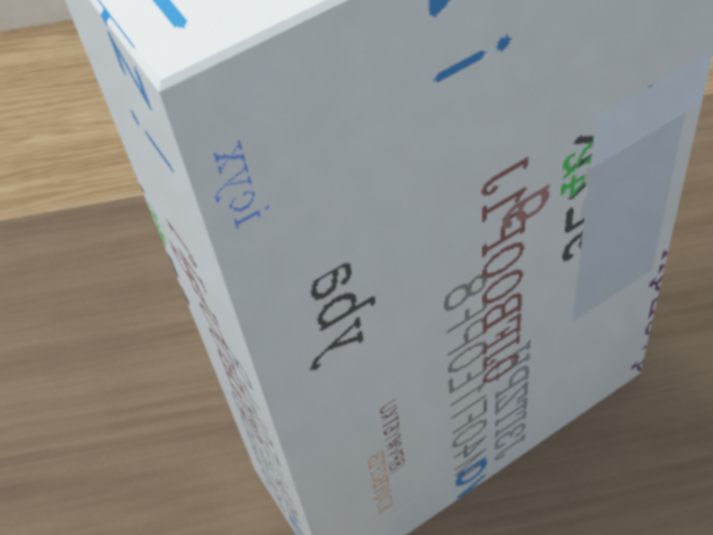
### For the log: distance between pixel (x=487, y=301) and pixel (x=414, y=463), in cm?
5.1

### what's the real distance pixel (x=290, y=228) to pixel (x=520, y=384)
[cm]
10.4

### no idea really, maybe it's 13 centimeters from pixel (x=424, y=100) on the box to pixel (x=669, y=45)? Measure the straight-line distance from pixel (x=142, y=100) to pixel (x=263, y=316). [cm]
4.3

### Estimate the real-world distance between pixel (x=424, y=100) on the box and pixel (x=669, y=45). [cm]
5.2

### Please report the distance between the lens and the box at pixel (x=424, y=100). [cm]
15.3

